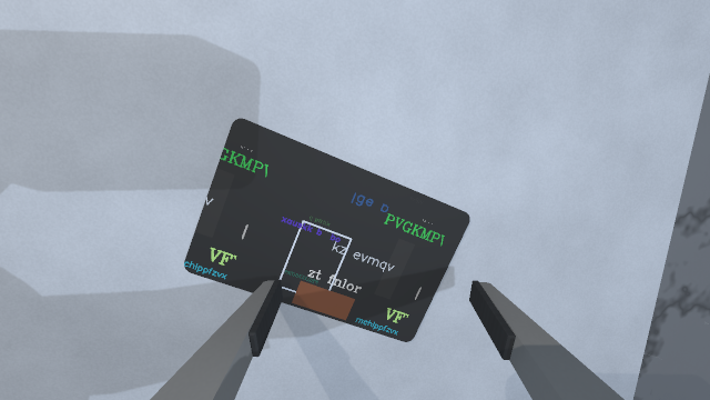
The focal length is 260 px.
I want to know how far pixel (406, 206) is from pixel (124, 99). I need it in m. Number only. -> 0.093
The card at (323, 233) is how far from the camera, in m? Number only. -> 0.089
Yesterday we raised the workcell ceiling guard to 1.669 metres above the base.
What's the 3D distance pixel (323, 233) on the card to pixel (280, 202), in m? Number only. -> 0.018
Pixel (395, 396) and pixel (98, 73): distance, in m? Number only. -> 0.149
